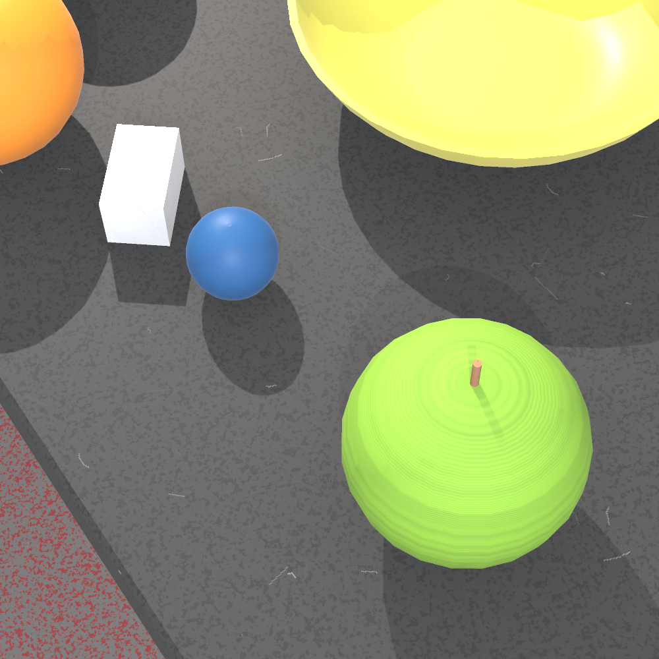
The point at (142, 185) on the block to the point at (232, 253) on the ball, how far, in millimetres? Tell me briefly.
Around 48mm.

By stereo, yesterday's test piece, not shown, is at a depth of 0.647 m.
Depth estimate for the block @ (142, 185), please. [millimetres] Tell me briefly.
476mm.

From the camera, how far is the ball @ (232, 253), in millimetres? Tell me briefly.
Somewhere near 451mm.

